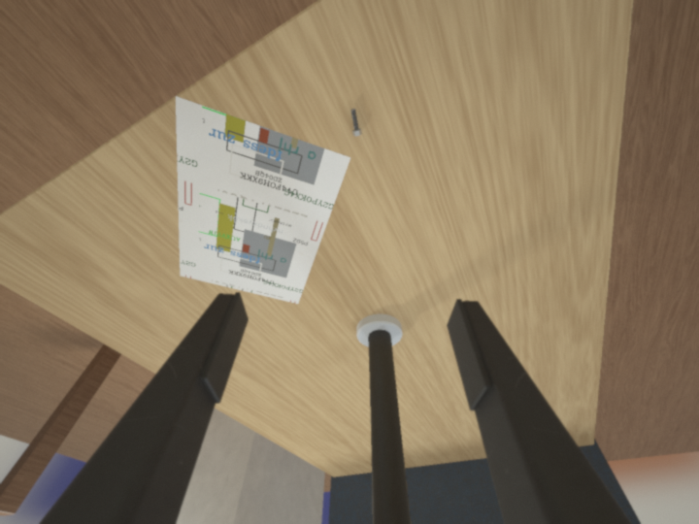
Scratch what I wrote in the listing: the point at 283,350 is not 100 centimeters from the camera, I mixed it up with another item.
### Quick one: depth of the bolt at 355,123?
35 centimeters

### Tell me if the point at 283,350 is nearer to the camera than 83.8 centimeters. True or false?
true

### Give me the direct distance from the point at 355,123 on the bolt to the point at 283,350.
50.4 centimeters

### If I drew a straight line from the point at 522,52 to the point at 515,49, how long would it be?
0.9 centimeters

